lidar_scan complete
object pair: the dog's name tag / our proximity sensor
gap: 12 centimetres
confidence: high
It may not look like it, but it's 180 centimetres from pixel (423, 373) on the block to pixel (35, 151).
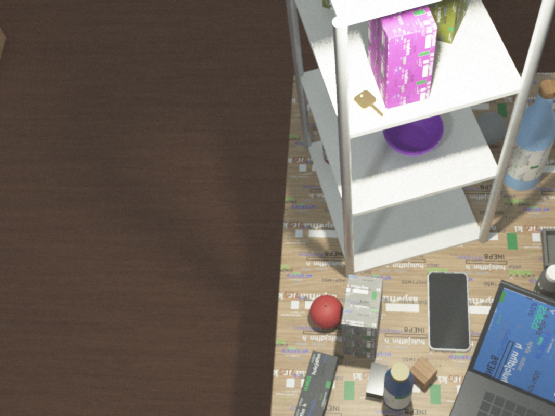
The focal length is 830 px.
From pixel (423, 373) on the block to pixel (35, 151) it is 180 centimetres.
